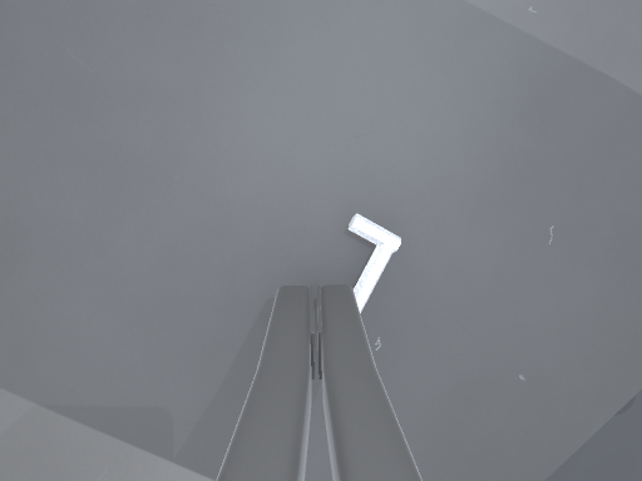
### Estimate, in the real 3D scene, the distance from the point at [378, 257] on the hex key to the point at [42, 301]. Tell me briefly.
Roughly 95mm in a straight line.

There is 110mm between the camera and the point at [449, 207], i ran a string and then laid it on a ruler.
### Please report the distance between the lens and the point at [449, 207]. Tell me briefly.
The depth is 110mm.

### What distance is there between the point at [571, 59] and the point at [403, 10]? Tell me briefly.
I get 58mm.

